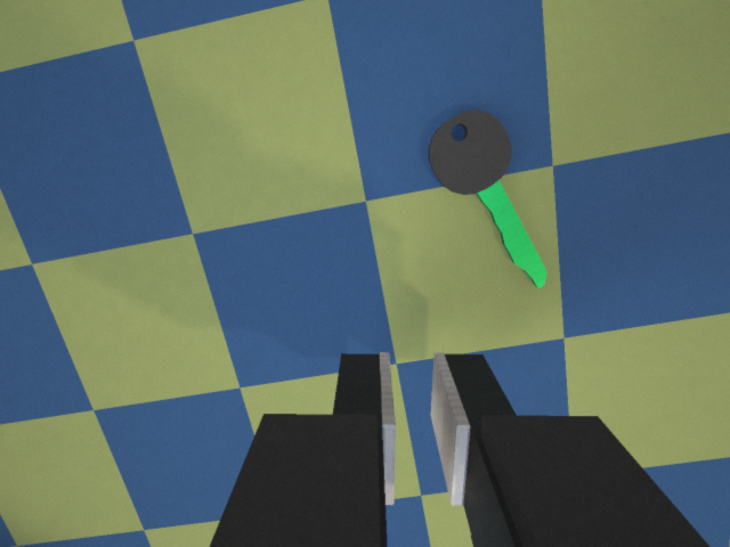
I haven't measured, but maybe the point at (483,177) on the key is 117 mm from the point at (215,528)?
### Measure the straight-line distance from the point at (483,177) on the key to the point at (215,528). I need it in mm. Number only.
141

